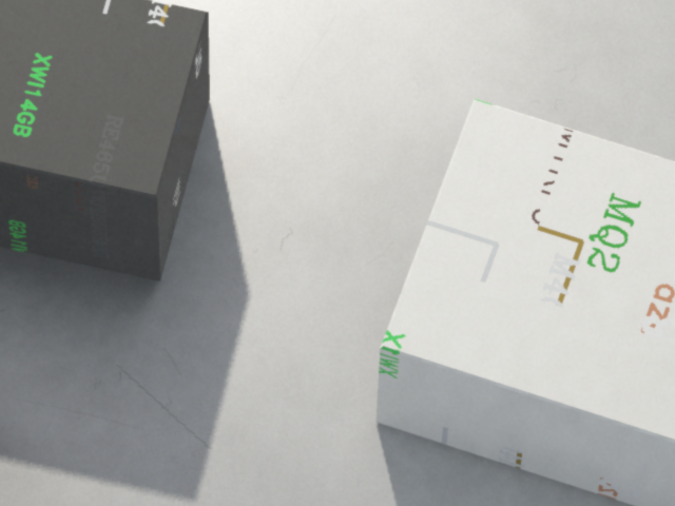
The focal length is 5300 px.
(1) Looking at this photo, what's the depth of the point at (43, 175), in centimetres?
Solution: 169cm.
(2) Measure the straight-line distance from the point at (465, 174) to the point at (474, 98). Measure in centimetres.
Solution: Approximately 8cm.
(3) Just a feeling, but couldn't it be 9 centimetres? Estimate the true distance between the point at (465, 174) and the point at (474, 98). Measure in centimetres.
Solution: My estimate is 8cm.
